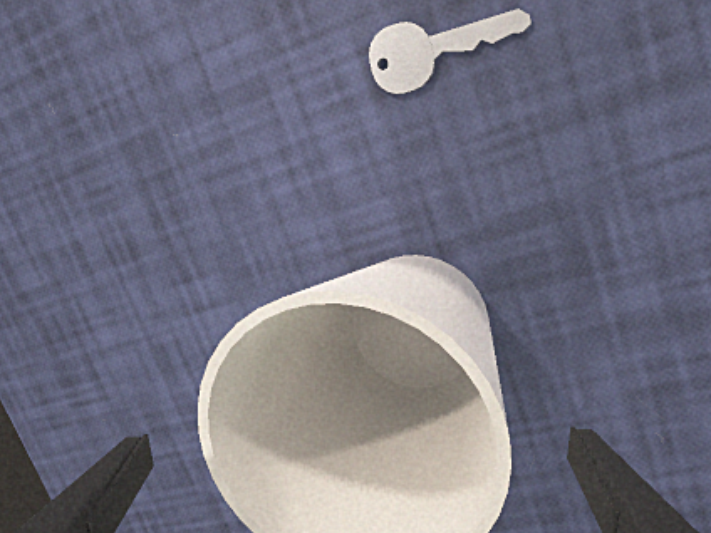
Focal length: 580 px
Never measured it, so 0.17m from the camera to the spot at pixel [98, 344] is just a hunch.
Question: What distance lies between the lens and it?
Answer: Looks like 0.274m.

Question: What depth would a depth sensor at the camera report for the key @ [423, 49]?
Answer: Its depth is about 0.197m.

